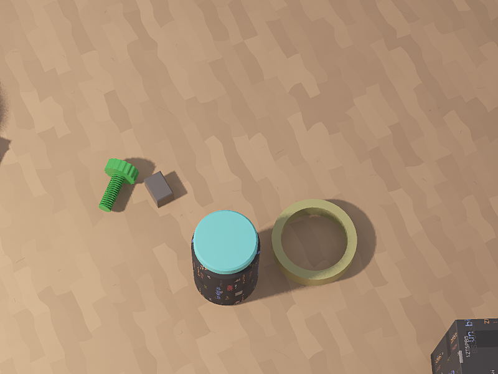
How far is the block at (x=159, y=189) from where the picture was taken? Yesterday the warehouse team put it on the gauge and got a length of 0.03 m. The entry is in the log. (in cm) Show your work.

True span = 3.0 cm (from the question)
Opposite edges: (151, 175), (167, 203)
Apparent span = √((167 − 151)² + (203 − 175)²) = 32 px
Focal length ≈ 1140 px
Distance = focal length × true span ÷ apparent span = 1140 × 3.0 ÷ 32 = 106.9 cm
